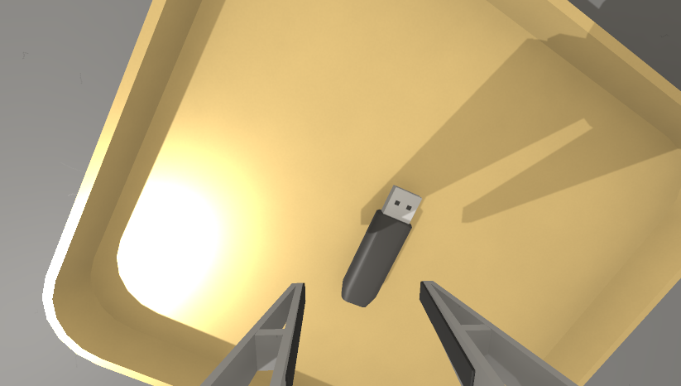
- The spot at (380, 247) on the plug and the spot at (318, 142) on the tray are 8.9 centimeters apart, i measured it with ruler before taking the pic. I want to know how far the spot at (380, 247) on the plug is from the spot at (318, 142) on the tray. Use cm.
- Straight line: 8.9 centimeters.
